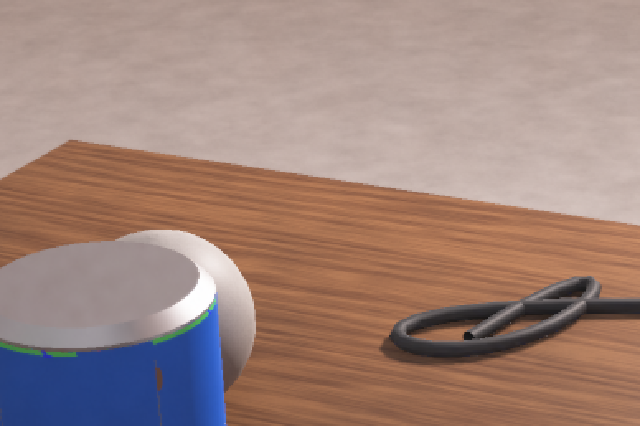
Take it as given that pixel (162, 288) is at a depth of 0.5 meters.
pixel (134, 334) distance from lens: 0.48 meters
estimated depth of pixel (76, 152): 0.89 meters
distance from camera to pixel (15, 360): 0.49 meters
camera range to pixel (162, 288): 0.5 meters
